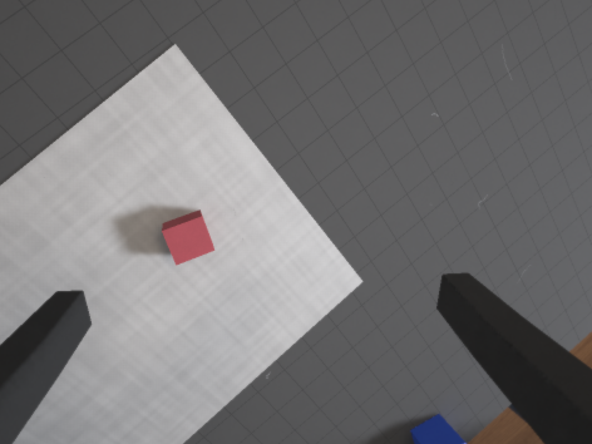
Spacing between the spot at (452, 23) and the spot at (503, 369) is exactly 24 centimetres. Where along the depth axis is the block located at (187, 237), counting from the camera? 20.1 centimetres
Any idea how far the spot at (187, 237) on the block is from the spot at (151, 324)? 7 centimetres
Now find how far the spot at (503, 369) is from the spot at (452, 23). 24 centimetres
